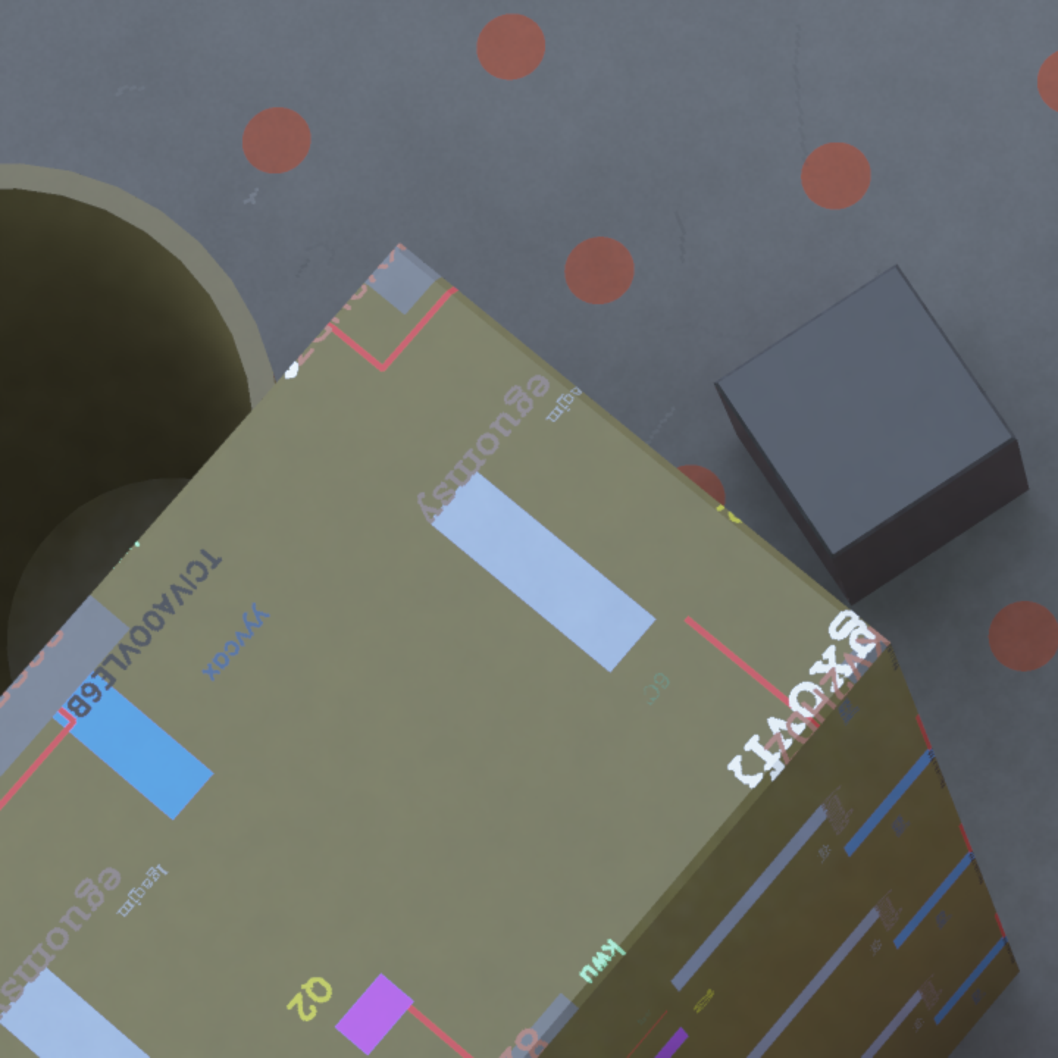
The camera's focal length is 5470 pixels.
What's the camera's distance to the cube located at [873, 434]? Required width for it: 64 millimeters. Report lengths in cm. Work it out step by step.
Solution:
True size ≈ 2.9 cm
Opposite edges: (778, 497), (969, 370)
Apparent size = sqrt((969 - 778)^2 + (497 - 370)^2) = 229 px
Distance from the camera = focal length * true size / apparent size = 5470 * 2.9 / 229 = 69.3 cm
